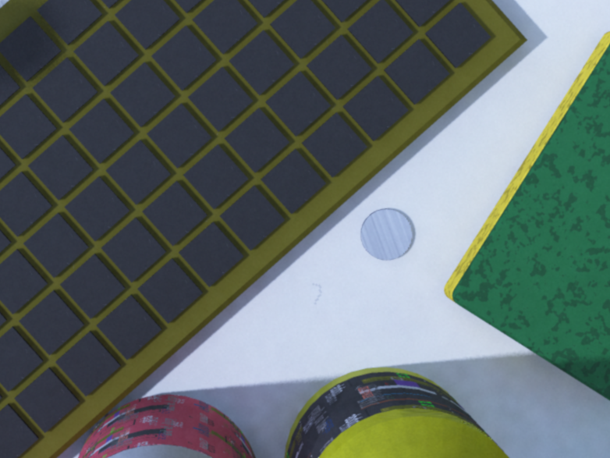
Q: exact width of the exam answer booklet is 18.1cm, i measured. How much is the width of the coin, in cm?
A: Roughly 1.8cm.
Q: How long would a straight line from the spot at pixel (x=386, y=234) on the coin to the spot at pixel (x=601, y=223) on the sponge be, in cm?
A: Roughly 7.6cm.
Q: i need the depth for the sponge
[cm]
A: Roughly 67.5cm.
